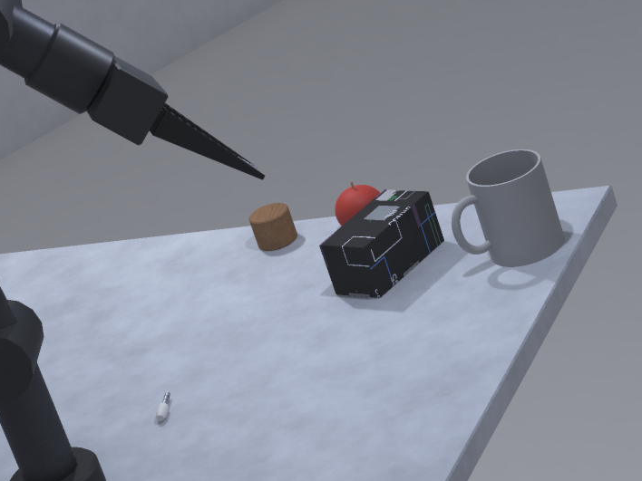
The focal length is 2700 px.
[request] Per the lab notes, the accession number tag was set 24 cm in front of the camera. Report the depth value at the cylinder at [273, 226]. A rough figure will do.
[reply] About 325 cm from the camera.
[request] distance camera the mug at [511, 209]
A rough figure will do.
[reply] It's 299 cm away.
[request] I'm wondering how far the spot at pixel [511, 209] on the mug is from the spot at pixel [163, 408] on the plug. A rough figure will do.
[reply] Looks like 44 cm.
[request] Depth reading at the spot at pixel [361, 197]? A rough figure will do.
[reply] Approximately 320 cm.
